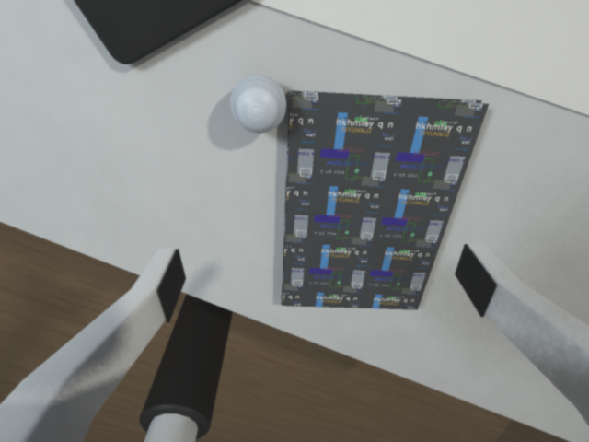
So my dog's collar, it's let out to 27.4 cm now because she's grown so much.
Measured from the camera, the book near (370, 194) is 26.6 cm away.
